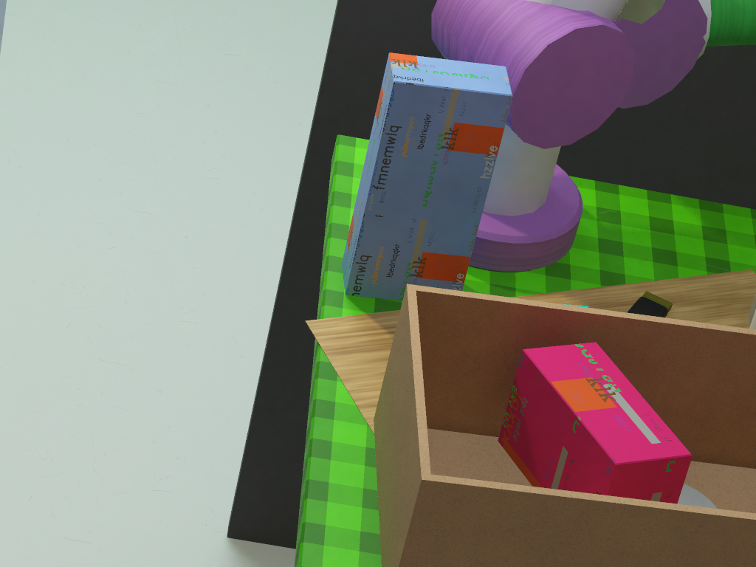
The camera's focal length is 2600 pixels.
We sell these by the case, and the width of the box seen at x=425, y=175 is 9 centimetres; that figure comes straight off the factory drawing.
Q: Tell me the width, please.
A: 9 centimetres
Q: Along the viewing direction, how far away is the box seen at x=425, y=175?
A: around 184 centimetres
